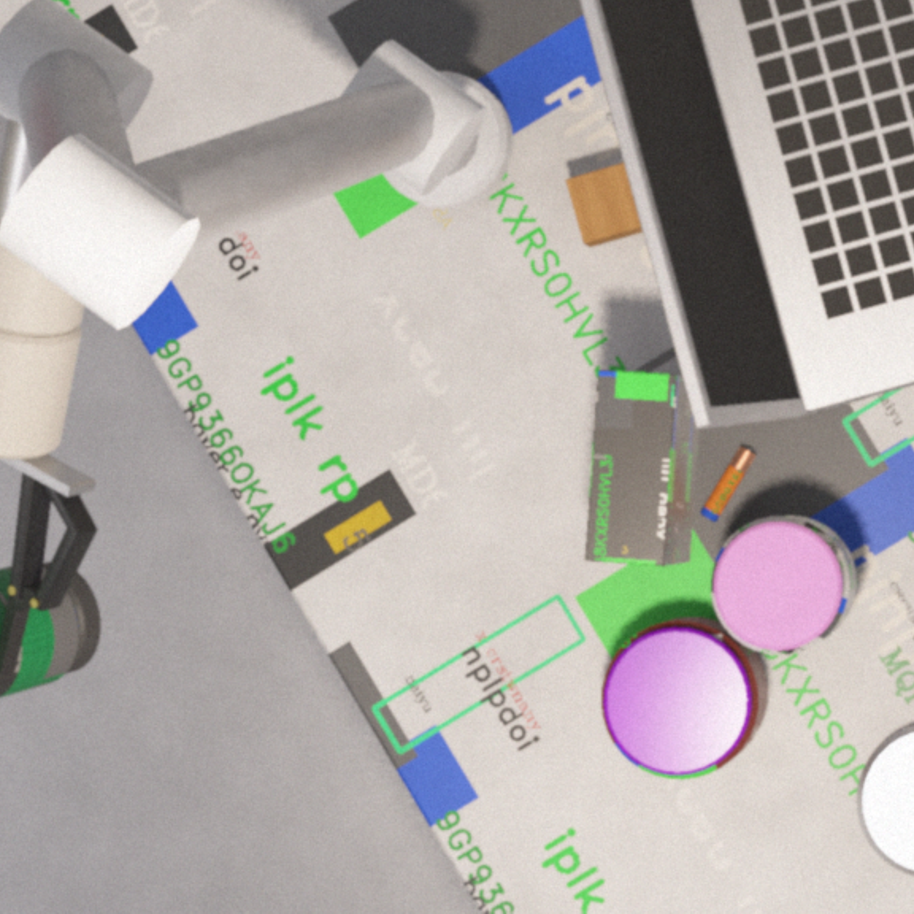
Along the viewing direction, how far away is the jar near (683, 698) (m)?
2.24 meters
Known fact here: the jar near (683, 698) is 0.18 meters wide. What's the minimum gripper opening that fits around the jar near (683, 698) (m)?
0.18 meters
